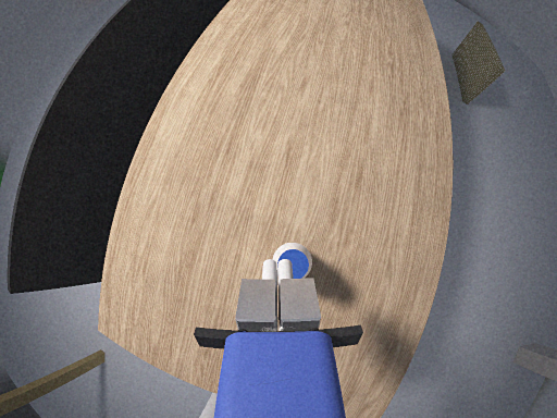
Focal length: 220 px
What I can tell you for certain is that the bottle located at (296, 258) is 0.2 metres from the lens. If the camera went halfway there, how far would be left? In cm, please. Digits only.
10
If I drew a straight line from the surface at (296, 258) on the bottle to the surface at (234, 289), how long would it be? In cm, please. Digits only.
12.6
